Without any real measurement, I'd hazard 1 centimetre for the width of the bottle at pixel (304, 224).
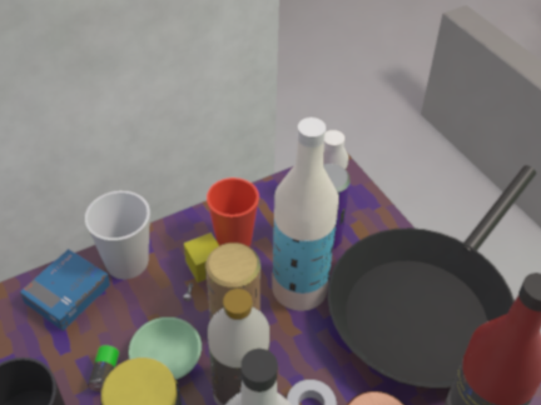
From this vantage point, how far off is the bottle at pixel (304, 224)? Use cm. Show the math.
True size: about 7.3 cm
Endpoints: (274, 212), (335, 214)
Size in the image = sqrt((335 - 274)^2 + (214 - 212)^2) = 61 px
Focal length: about 720 px
Distance from the camera = focal length * true size / size in the image = 720 * 7.3 / 61 = 86.2 cm
